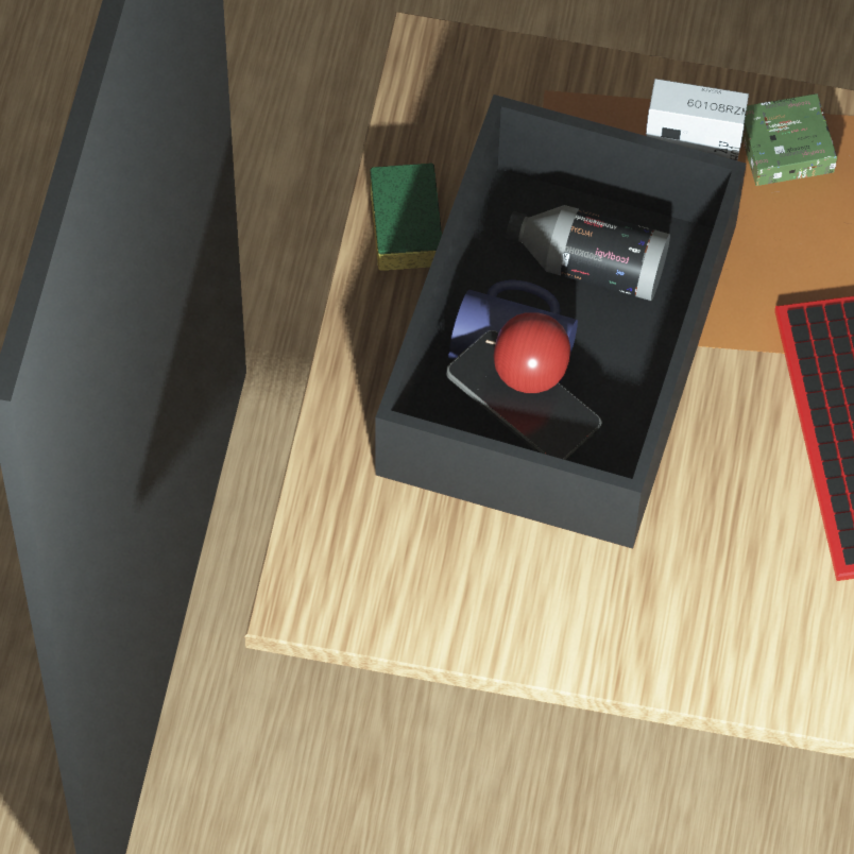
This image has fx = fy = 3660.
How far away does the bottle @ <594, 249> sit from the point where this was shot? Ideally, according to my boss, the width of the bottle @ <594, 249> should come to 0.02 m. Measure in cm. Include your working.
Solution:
Actual size ~ 6.8 cm
Endpoints: (576, 280), (594, 213)
Apparent size = sqrt((594 - 576)**2 + (280 - 213)**2) = 69 px
Depth = focal length * actual size / apparent size = 3660 * 6.8 / 69 = 360.7 cm
